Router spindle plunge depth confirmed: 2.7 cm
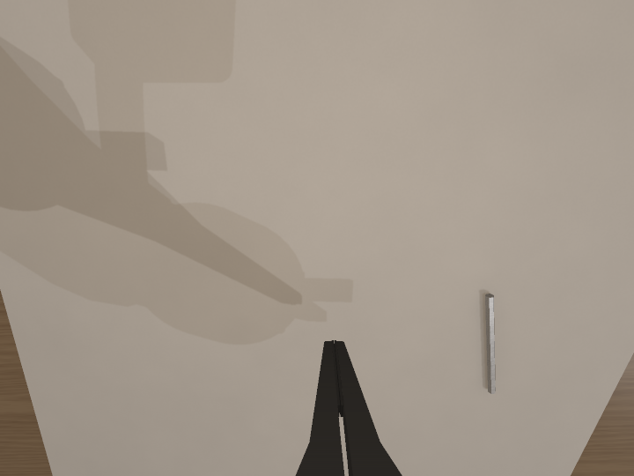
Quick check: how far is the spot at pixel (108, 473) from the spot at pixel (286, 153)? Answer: About 21.9 cm
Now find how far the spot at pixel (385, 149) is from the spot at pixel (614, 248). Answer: About 11.1 cm
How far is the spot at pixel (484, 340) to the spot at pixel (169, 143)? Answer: About 16.9 cm
